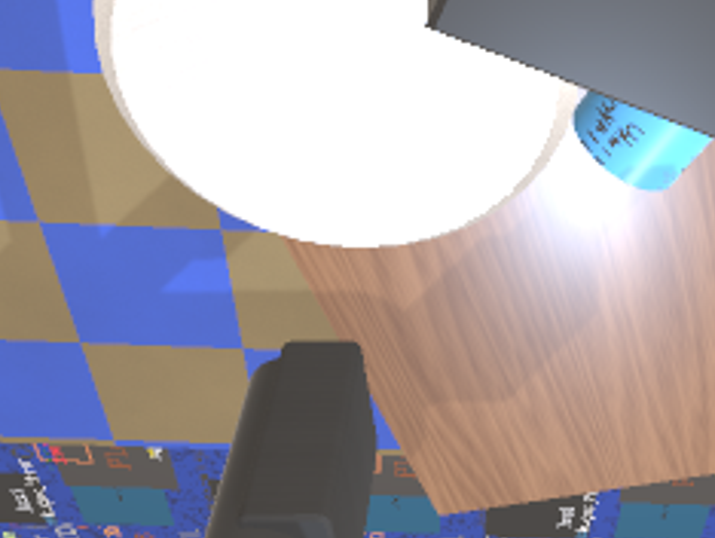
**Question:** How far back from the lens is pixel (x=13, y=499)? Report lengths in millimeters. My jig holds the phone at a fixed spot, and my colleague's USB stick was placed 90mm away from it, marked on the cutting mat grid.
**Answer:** 1503 mm

